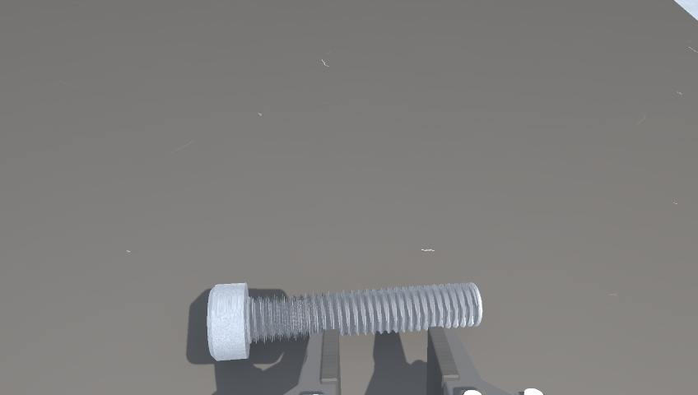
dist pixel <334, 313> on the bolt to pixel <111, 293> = 10.7 cm
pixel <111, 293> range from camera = 23.5 cm
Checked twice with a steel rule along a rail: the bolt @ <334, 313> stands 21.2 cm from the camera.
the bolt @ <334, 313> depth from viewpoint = 21.2 cm
